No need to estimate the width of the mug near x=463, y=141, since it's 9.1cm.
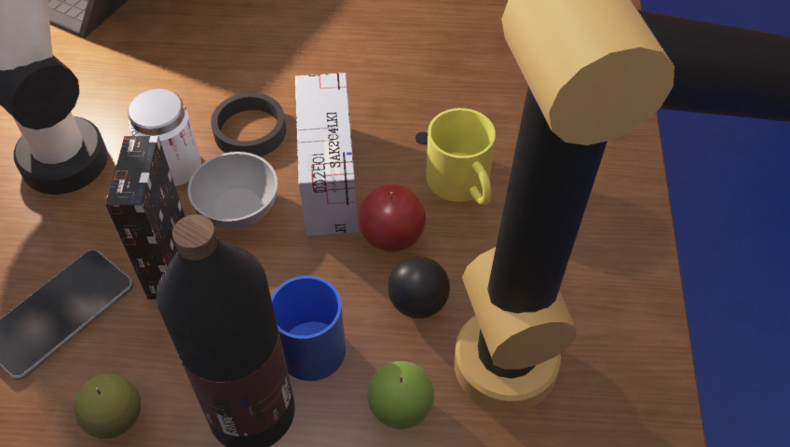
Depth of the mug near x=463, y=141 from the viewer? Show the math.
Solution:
True size = 9.1 cm, as given
Edges: (427, 153), (491, 157)
Size in the image = √((491 − 427)² + (157 − 153)²) = 64 px
Focal length ≈ 860 px
Distance from the camera = focal length × true size ÷ size in the image = 860 × 9.1 ÷ 64 = 122.3 cm
